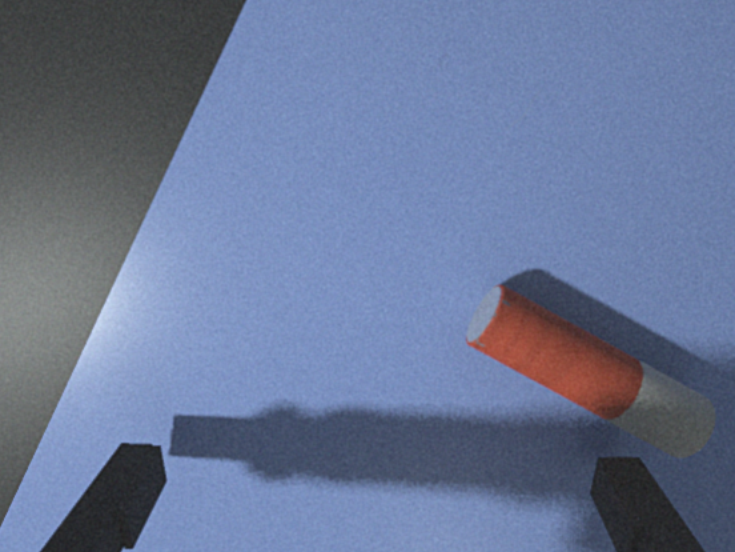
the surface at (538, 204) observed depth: 11.2 cm
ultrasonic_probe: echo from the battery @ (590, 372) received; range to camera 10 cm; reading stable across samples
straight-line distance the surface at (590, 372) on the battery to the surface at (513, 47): 6.4 cm
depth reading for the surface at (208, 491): 12.4 cm
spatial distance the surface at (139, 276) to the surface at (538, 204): 8.6 cm
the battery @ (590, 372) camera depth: 10 cm
